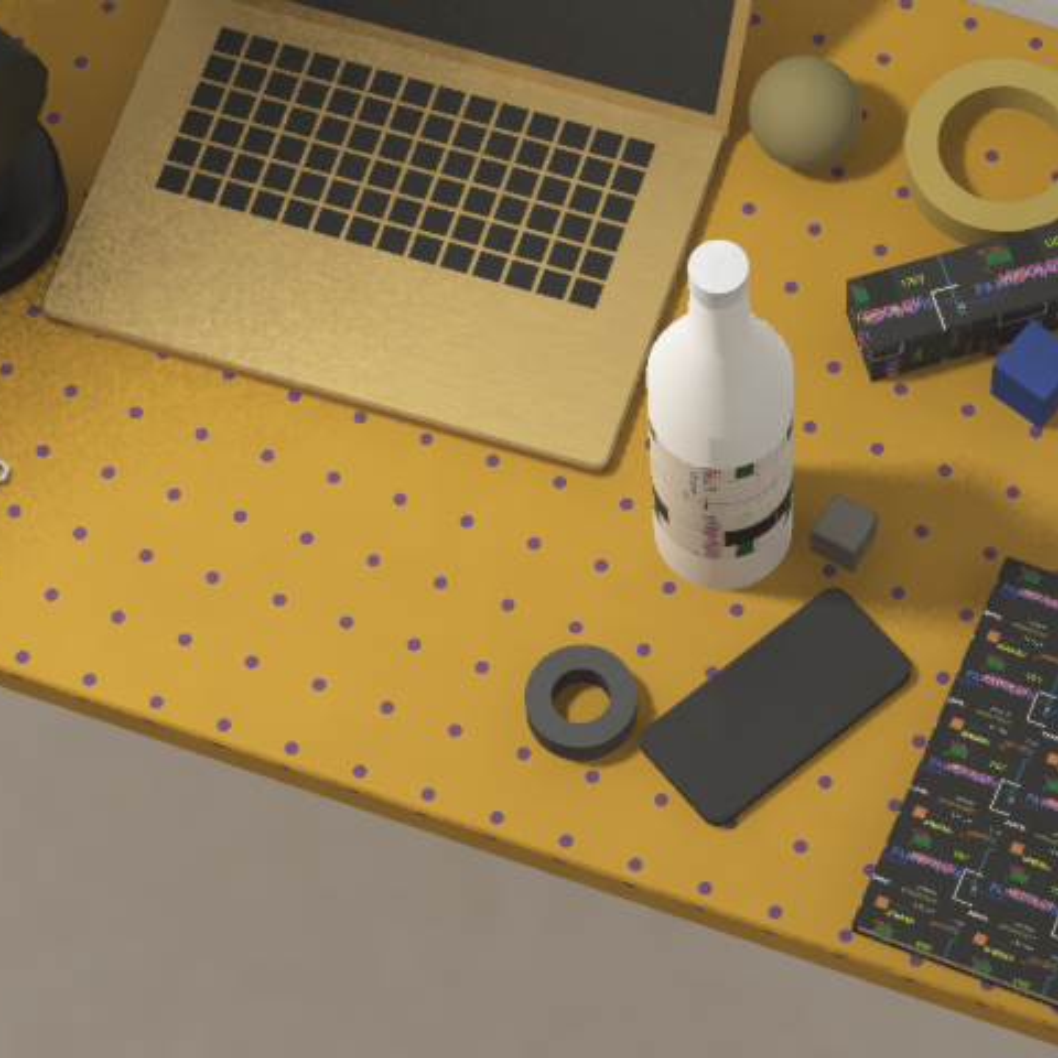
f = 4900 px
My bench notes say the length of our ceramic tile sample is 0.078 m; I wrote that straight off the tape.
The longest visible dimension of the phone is 0.14 m.
